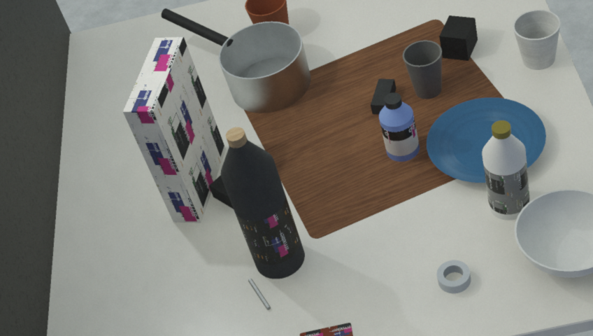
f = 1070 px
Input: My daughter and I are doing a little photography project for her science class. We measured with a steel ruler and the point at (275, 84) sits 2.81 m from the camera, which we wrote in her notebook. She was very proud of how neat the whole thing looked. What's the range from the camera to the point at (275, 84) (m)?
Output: 2.81 m
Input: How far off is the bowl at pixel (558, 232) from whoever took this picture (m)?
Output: approximately 2.39 m
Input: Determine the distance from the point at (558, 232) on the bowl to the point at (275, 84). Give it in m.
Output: approximately 0.85 m
